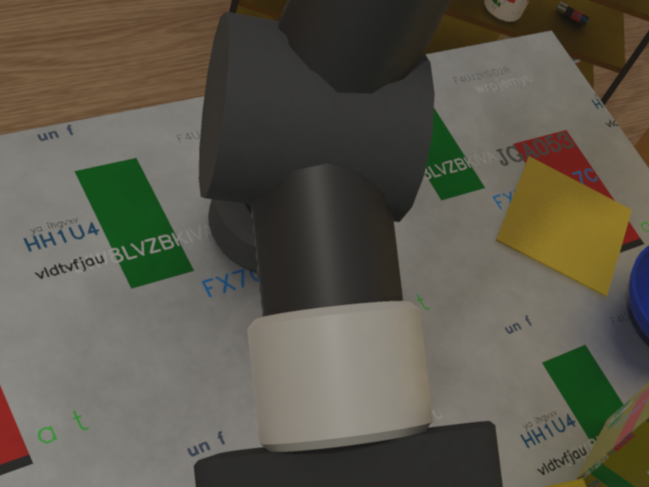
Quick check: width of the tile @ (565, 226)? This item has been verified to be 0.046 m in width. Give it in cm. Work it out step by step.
Real span ~ 4.6 cm (as stated)
There's nothing to calculate: the width is 4.6 cm.
